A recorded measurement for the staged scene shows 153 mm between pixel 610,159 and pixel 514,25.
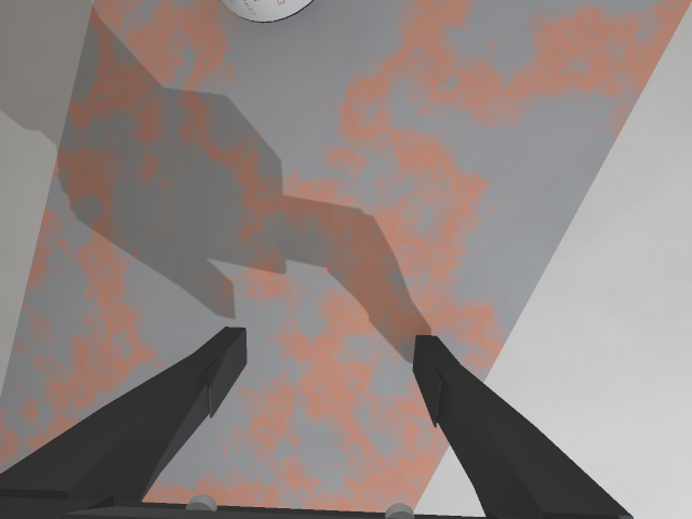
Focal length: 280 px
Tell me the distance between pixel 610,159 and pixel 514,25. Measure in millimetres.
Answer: 153
